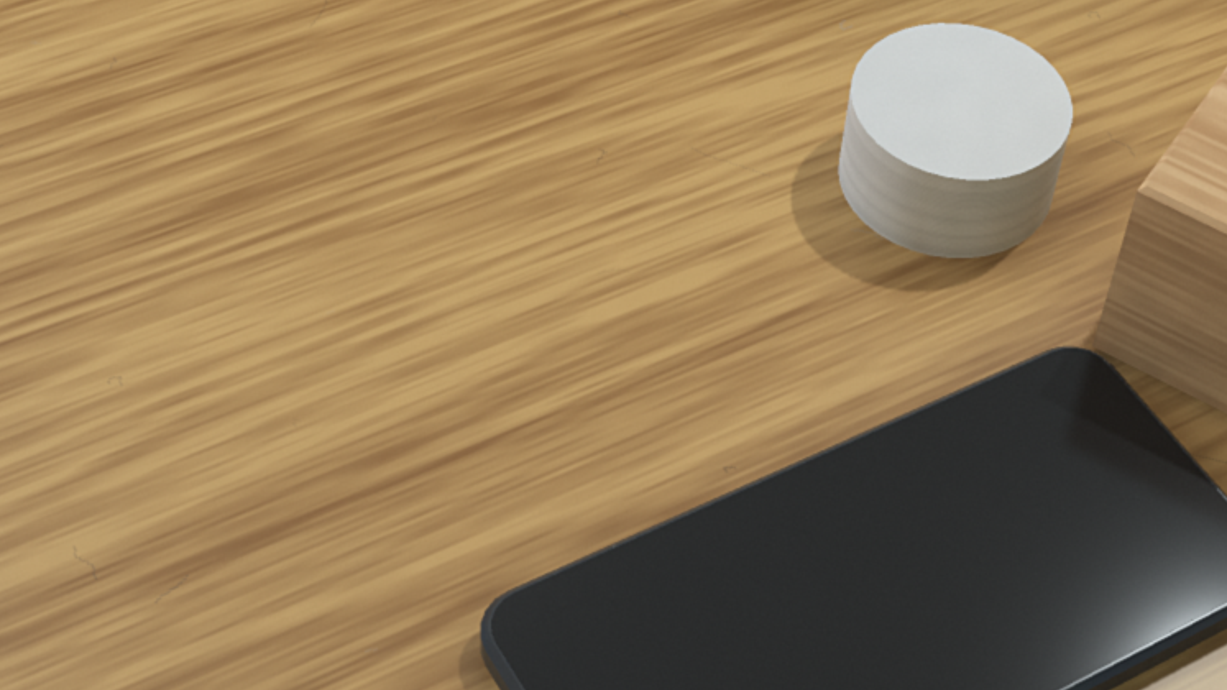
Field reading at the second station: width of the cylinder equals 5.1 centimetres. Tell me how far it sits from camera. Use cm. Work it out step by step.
True size: about 5.1 cm (as stated)
Endpoints: (847, 114), (1060, 167)
Size in the image = sqrt((1060 - 847)^2 + (167 - 114)^2) = 219 px
Focal length: about 2440 px
Depth = focal length * true size / size in the image = 2440 * 5.1 / 219 = 56.8 cm
